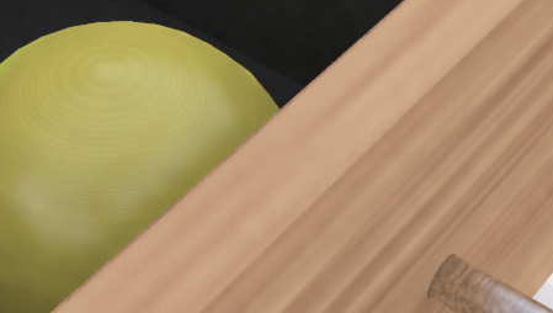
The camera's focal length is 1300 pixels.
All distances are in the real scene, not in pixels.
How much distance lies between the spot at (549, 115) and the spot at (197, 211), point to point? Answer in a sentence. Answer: The direct distance between the spot at (549, 115) and the spot at (197, 211) works out to 85 mm.
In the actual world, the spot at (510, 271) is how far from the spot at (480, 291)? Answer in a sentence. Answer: In the real scene, the spot at (510, 271) and the spot at (480, 291) are separated by 43 mm, point to point.
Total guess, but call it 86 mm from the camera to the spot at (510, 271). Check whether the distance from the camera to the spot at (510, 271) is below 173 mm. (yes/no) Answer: No.
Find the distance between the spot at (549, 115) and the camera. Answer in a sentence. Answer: The spot at (549, 115) is at a depth of 209 mm.
